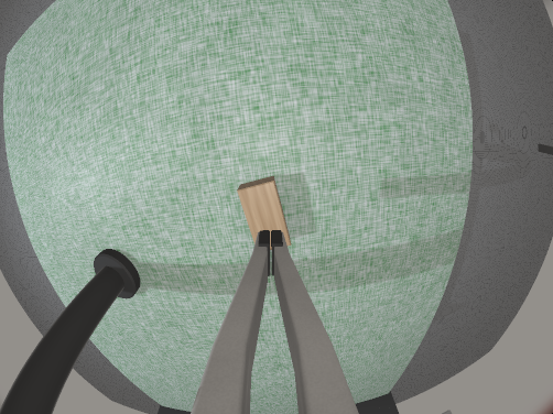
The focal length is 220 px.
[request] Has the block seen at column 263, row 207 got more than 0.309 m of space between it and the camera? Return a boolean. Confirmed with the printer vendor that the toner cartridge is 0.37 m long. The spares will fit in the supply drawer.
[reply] False.
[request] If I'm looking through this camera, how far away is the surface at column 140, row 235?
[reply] About 0.259 m.
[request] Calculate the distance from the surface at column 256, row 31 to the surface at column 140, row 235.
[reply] About 0.299 m.
